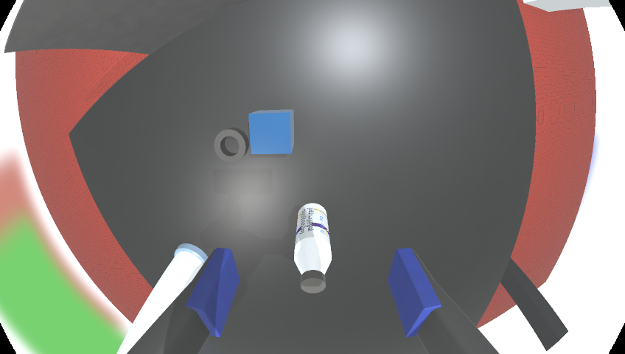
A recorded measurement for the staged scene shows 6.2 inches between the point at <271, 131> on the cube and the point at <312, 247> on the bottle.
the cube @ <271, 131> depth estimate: 10.6 inches
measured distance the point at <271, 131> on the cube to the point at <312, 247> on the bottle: 6.2 inches
